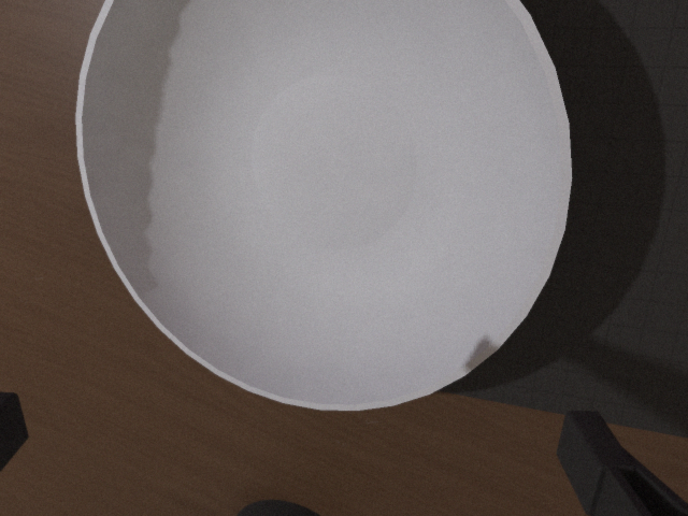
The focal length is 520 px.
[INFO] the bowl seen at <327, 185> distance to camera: 23.8 cm
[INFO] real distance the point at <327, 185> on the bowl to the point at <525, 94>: 9.6 cm
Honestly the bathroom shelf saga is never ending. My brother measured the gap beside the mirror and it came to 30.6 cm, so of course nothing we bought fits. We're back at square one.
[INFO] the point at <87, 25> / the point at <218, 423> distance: 22.9 cm
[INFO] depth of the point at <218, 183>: 25.1 cm
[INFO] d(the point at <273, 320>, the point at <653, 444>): 18.4 cm
